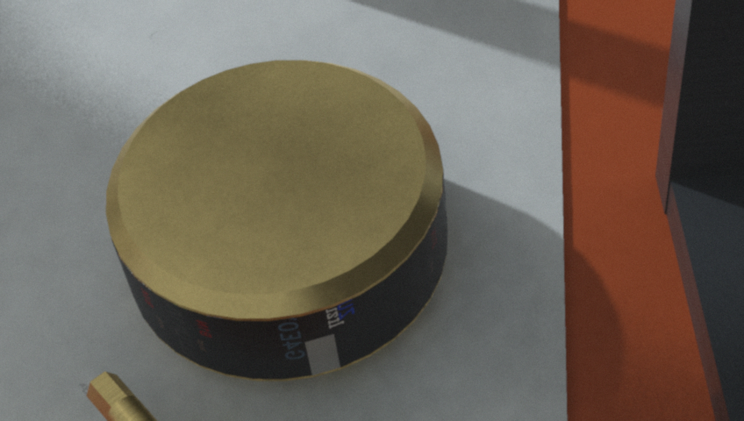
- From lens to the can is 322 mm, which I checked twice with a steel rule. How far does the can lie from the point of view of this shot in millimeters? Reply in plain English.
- The depth is 322 mm.
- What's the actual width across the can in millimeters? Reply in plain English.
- 81 mm
